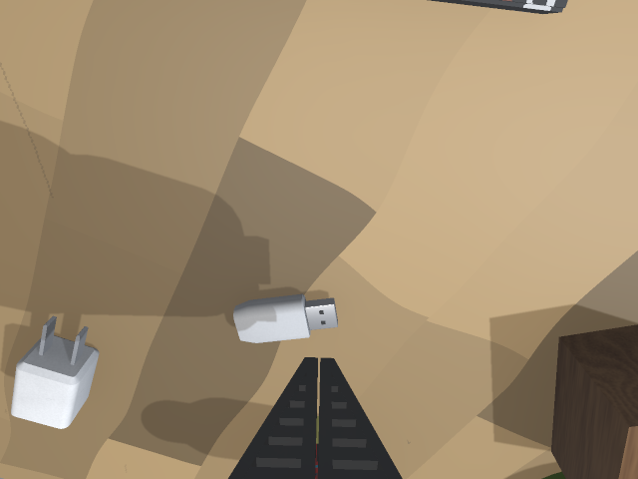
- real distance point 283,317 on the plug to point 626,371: 13.3cm.
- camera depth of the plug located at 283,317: 15.5cm.
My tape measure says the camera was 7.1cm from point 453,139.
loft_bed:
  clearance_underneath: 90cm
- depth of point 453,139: 7.1cm.
